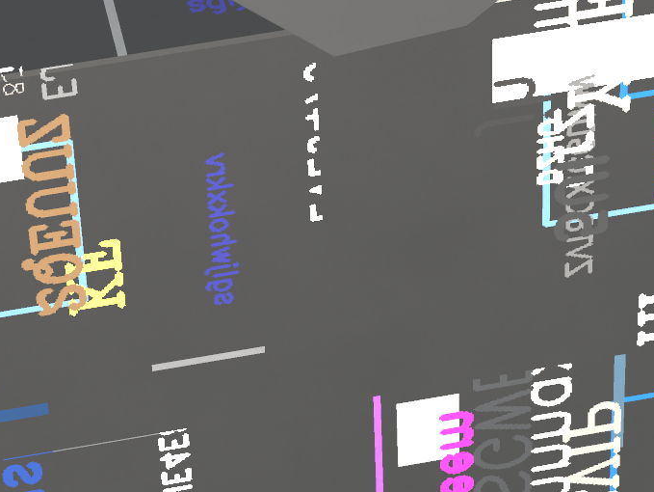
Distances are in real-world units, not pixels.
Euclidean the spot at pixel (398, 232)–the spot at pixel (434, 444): 2.5in
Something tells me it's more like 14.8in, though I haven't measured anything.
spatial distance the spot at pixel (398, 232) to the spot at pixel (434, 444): 2.5in
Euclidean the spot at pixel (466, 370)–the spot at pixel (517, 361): 0.4in
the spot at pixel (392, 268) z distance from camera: 32.3in
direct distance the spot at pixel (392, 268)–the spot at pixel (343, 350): 0.9in
